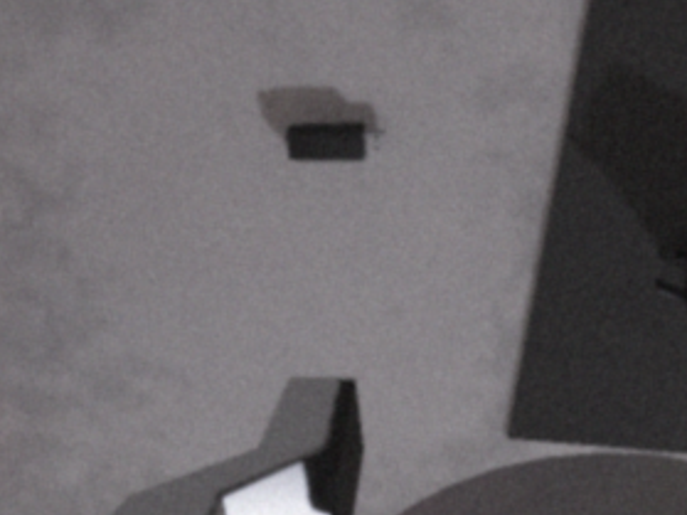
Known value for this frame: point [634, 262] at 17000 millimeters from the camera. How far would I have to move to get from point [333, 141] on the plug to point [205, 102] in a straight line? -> approximately 42 millimeters
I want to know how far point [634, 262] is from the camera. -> Roughly 345 millimeters. The 17000 millimeters figure must have the wrong number or unit.
